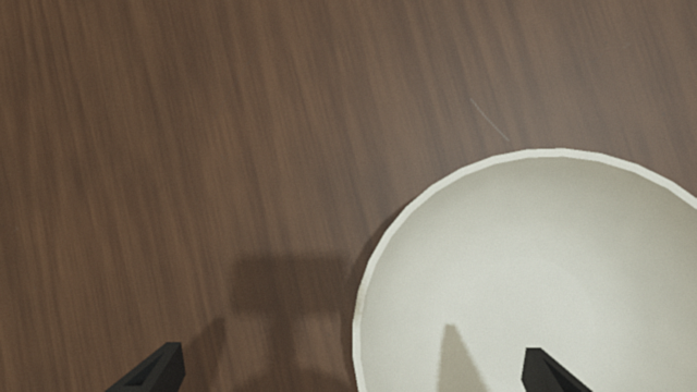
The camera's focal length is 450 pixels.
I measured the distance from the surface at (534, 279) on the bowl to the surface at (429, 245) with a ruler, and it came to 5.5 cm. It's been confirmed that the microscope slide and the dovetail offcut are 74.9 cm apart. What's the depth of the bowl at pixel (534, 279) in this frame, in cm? around 21.7 centimetres
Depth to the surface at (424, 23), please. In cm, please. around 23.8 centimetres
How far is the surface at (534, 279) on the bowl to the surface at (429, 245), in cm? 5.5 centimetres
